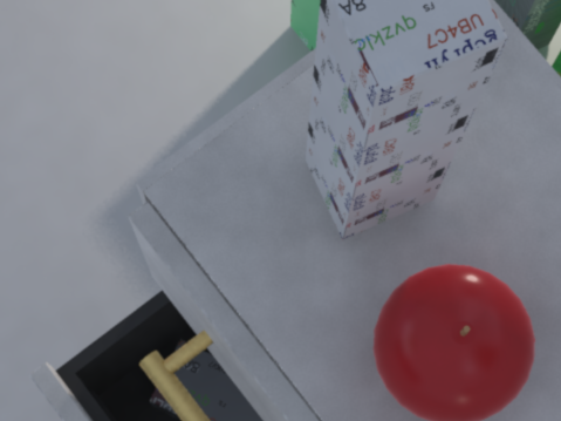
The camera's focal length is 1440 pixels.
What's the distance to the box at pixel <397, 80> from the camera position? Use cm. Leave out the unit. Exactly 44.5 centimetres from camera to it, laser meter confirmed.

44.5

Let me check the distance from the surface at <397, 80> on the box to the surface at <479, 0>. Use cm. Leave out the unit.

3.7

